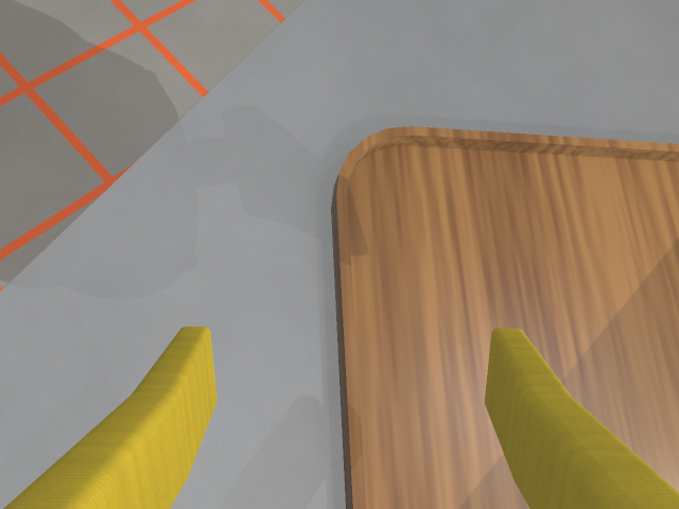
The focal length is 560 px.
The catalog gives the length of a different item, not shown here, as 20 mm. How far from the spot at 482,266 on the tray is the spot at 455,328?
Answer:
That's roughly 26 mm.
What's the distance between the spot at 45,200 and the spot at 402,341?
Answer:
roughly 126 mm
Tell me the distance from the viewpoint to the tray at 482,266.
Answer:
Maybe 201 mm.
